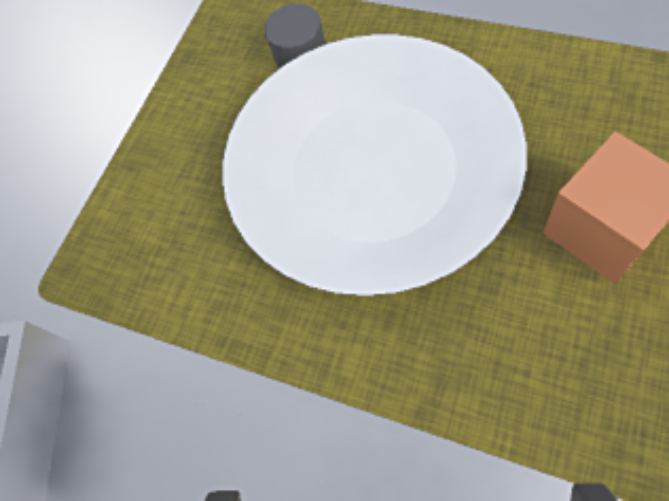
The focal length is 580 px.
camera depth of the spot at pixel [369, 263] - 321 mm
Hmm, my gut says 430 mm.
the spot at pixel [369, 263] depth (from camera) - 321 mm
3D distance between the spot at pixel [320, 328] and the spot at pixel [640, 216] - 172 mm
